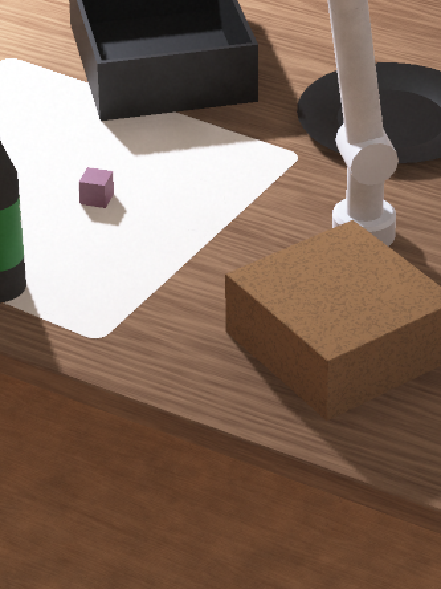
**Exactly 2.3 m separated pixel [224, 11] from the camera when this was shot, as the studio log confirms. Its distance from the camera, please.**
2.3 m

